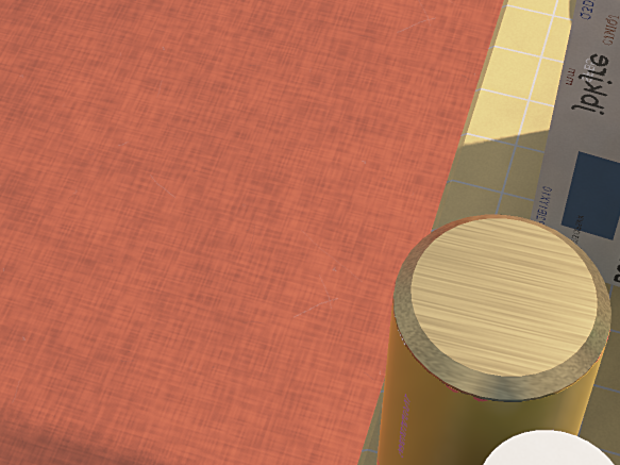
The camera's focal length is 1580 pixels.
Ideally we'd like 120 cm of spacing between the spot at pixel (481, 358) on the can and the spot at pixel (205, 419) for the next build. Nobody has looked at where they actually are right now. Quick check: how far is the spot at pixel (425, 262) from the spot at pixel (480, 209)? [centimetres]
17.7 cm
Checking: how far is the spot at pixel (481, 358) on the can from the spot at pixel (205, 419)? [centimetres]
111.3 cm
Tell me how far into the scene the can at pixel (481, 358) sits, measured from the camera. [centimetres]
37.3 cm
